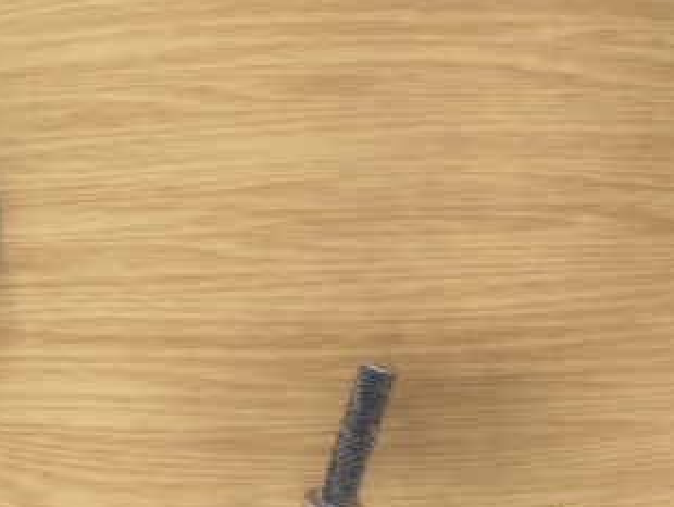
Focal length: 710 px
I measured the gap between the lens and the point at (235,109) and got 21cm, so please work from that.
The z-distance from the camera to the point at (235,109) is 21cm.
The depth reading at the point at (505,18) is 20.4cm.
